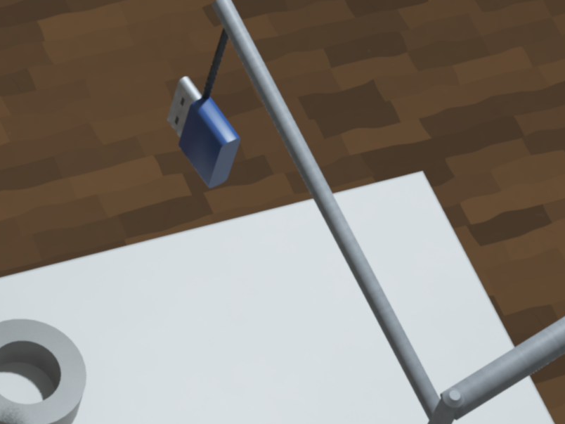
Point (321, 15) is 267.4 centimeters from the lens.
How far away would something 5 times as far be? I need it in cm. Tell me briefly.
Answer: Going by the figure you gave, it's 1337 cm.
